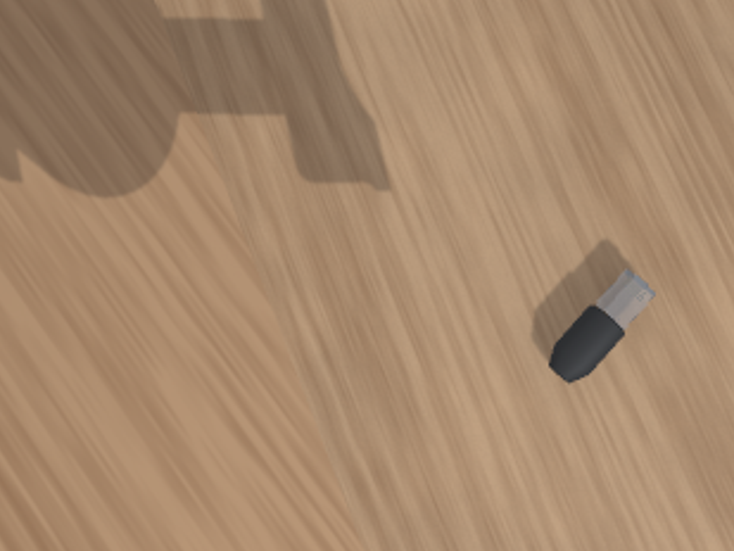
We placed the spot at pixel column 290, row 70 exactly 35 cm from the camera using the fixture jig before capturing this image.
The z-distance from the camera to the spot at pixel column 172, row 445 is 33 cm.
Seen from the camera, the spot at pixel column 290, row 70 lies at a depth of 35 cm.
